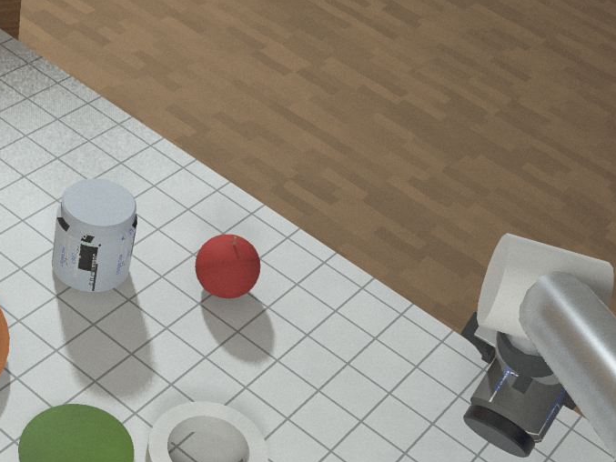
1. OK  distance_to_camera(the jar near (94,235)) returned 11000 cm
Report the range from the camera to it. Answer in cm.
11000 cm can't be right. It looks like about 113.3 cm.
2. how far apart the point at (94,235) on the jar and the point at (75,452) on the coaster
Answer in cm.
About 22.1 cm
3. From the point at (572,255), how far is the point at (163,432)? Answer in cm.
About 40.8 cm
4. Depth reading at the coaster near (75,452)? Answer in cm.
About 103.3 cm
